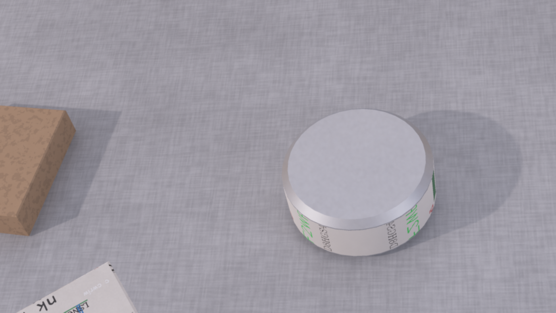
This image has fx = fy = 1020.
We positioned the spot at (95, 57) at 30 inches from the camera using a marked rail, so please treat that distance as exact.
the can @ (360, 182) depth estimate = 24 inches.
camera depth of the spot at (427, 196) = 24 inches.
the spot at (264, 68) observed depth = 29 inches.
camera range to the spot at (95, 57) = 30 inches.
